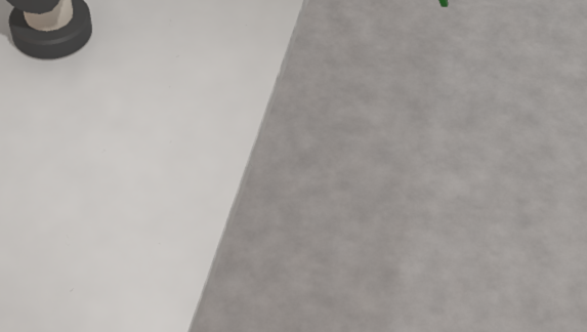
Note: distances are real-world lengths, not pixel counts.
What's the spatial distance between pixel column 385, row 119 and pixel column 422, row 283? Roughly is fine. About 47cm.
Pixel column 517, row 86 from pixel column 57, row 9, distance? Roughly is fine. Just about 147cm.
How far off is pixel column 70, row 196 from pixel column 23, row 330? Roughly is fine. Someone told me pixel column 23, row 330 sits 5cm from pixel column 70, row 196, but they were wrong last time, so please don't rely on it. That's roughly 19cm.
